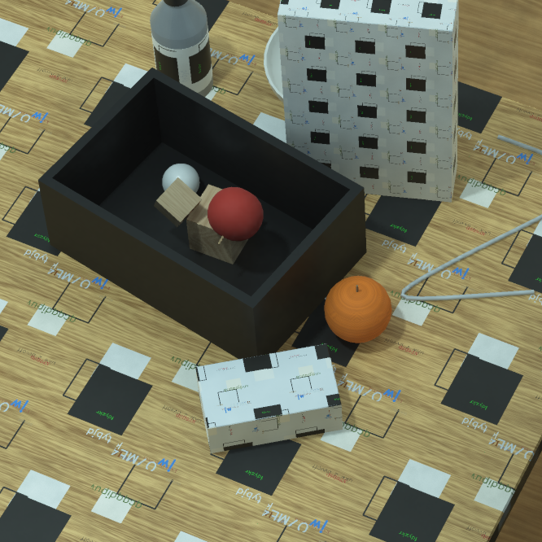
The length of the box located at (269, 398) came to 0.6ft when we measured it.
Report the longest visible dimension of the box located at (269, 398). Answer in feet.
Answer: 0.6
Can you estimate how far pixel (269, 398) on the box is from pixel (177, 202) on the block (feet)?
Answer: 1.1
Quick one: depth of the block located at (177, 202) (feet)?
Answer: 12.5
